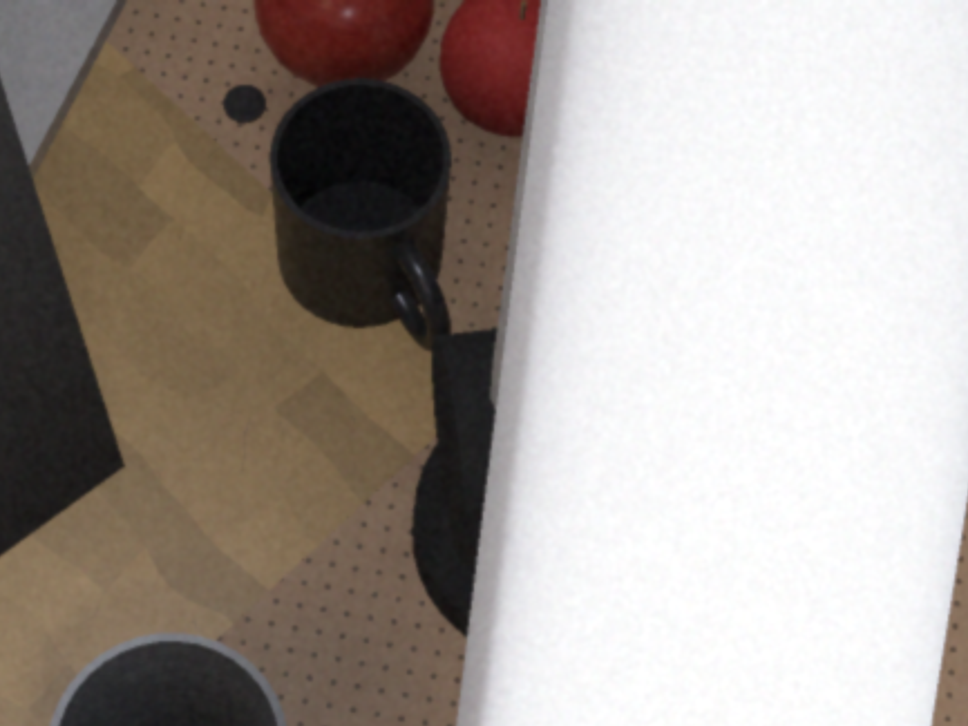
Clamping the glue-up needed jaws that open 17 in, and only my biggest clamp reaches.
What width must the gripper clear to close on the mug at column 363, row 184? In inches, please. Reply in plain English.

Maybe 2.7 in.

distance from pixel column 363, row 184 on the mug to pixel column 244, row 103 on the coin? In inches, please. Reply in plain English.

Looks like 2.7 in.

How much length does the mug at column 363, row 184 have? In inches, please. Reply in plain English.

4.2 in or so.

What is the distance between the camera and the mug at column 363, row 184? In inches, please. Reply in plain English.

Roughly 33.1 in.

